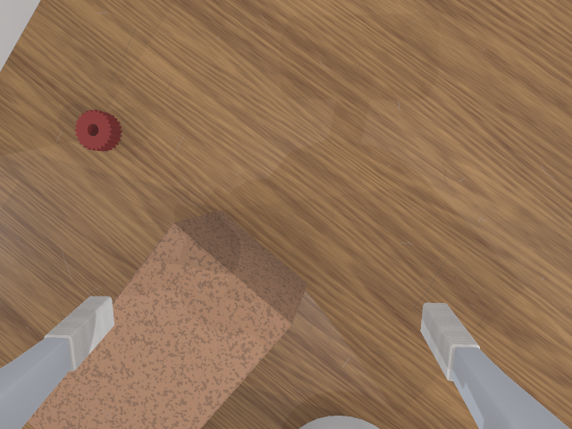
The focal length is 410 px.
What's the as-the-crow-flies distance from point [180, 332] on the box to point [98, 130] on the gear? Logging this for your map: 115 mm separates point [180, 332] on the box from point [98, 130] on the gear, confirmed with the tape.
115 mm
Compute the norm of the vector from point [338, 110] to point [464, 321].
119 mm
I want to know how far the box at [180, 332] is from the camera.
157 mm
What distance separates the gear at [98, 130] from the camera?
208 mm
